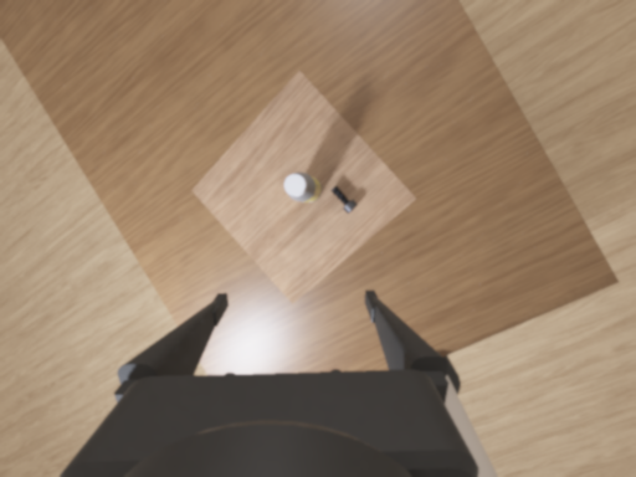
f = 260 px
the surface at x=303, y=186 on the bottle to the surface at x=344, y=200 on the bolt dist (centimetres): 11.1
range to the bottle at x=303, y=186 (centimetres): 36.3
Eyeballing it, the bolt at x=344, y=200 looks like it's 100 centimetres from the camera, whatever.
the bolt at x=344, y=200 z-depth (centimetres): 45.1
